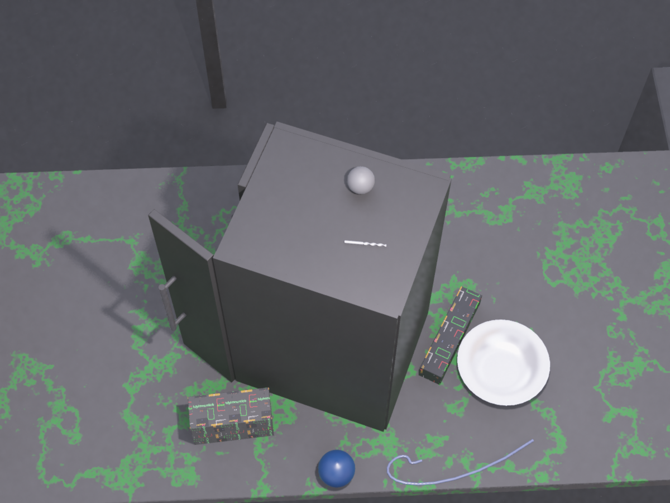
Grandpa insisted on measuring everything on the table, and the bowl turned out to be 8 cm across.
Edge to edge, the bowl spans 8 cm.
